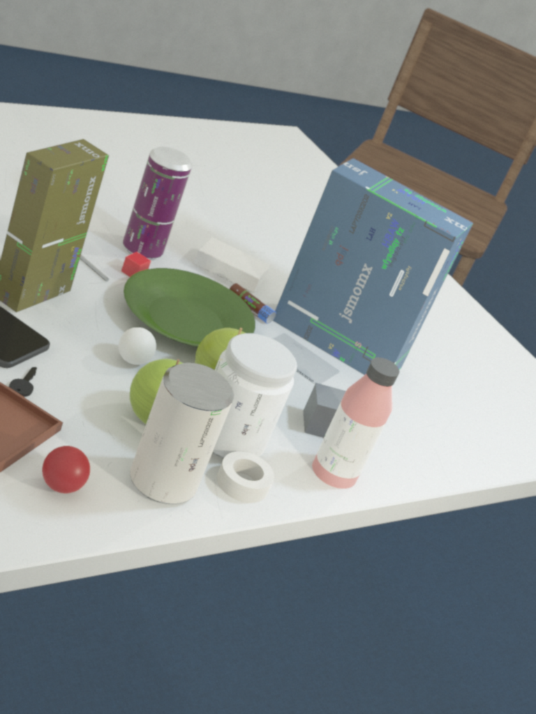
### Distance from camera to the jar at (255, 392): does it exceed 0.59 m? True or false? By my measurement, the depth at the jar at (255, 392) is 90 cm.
True

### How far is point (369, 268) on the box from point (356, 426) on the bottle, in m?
0.209 m

